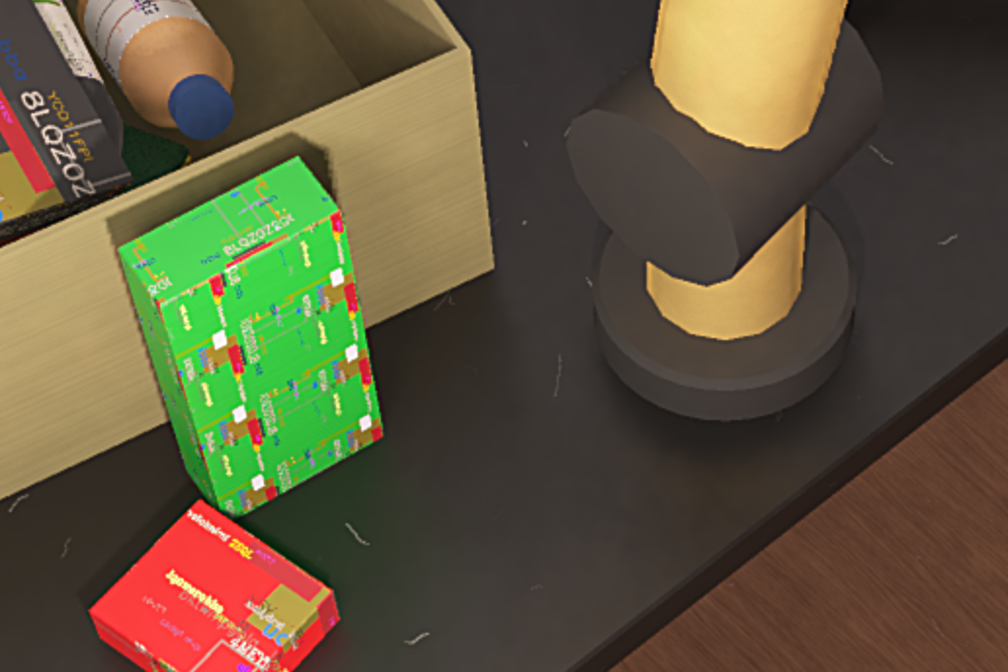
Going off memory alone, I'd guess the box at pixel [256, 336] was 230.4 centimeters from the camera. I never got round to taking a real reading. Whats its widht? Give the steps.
Depth ≈ 117.2 cm
Edge pixels: (158, 371), (359, 309)
Size in the image = sqrt((359 - 158)^2 + (371 - 309)^2) = 210 px
Focal length ≈ 2580 px
Real size = depth * size in the image / focal length = 117.2 * 210 / 2580 = 9.5 cm
